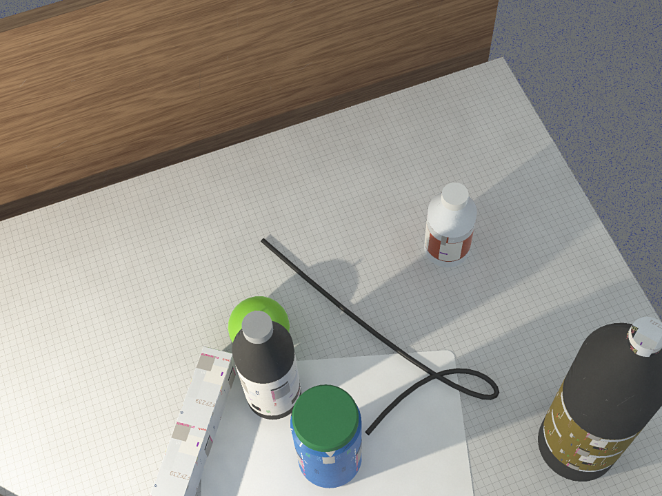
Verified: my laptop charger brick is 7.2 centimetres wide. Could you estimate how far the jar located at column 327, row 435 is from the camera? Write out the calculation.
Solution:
Real size ≈ 6.9 cm
Endpoints: (292, 436), (361, 436)
Apparent size = 361 − 292 = 69 px
Focal length ≈ 960 px
Distance = focal length × real size ÷ apparent size = 960 × 6.9 ÷ 69 = 96.0 cm
